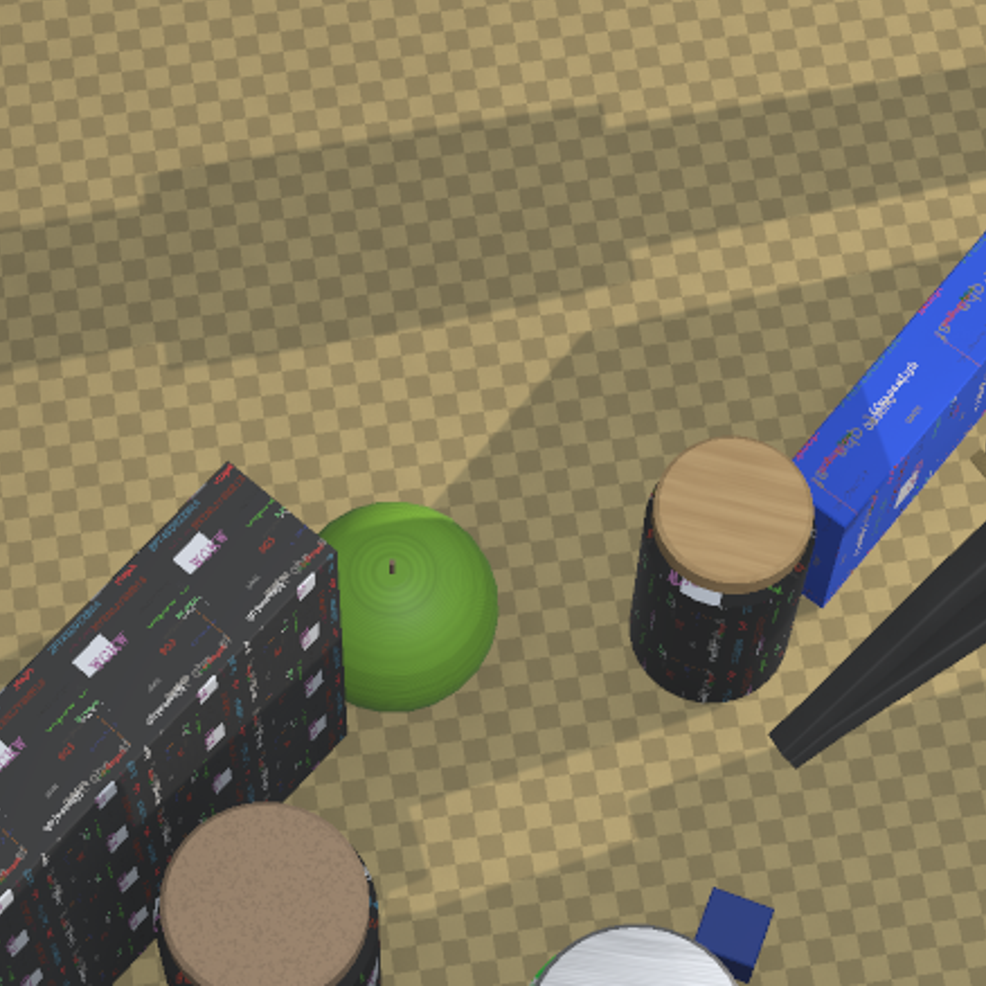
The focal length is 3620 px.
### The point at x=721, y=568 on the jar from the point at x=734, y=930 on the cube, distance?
0.15 m

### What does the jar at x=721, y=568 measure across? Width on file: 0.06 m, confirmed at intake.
0.06 m

